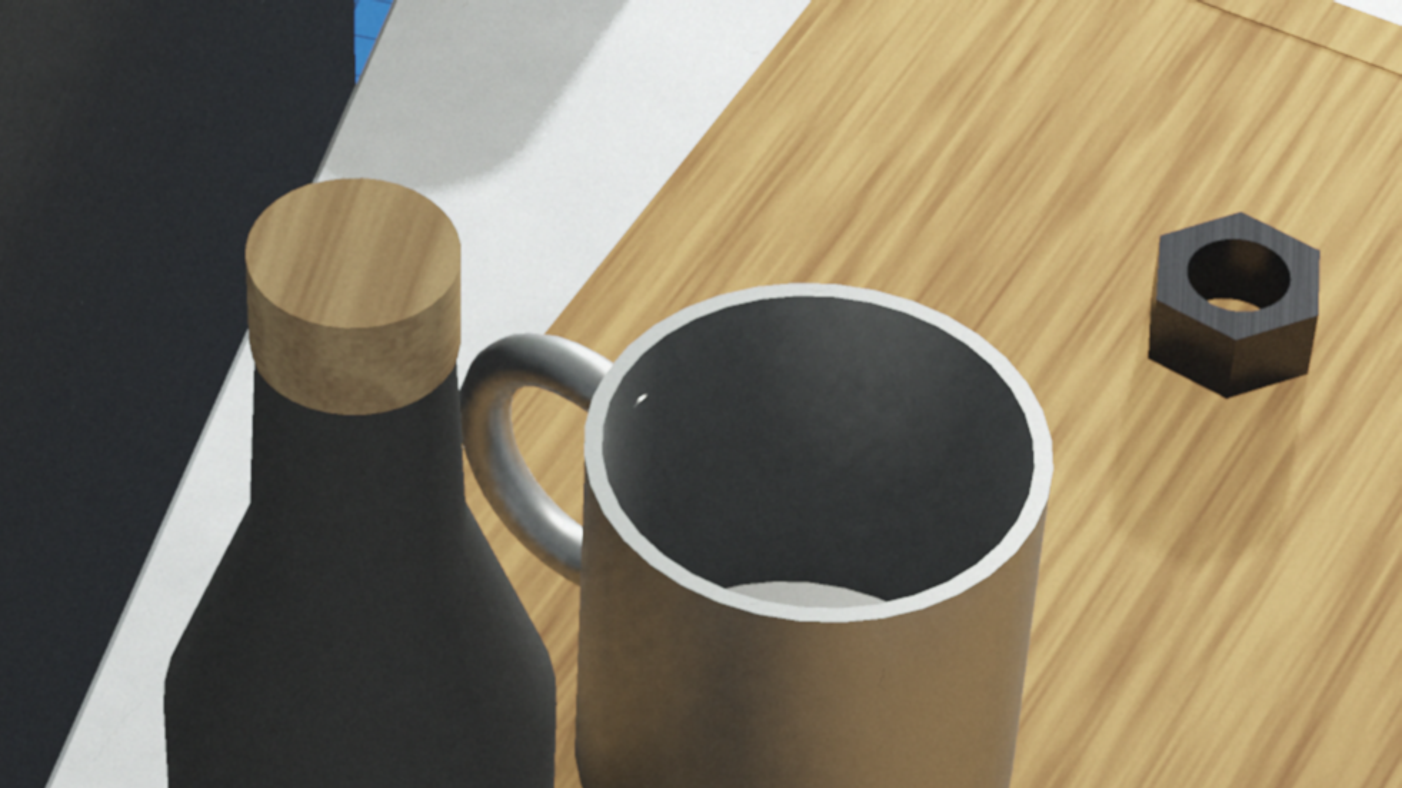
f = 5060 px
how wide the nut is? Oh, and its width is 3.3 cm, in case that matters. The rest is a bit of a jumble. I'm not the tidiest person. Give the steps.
True size = 3.3 cm (from the question)
So the width is 3.3 cm.
